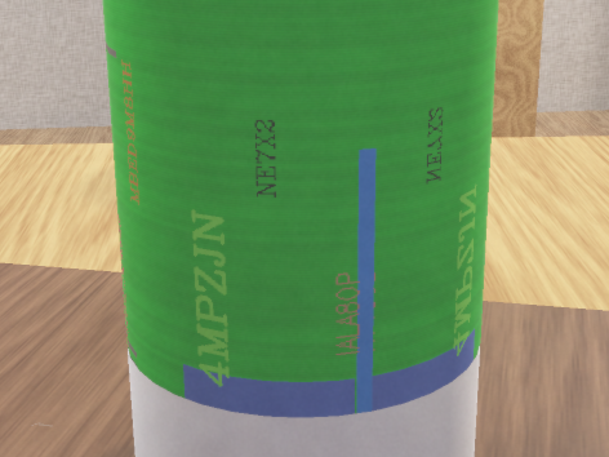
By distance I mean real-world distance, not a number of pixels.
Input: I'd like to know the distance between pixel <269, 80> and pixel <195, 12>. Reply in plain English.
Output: Approximately 19 mm.
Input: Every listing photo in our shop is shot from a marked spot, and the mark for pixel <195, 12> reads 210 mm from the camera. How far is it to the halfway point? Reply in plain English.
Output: It works out to 105 mm.
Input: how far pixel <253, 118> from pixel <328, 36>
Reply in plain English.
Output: 22 mm
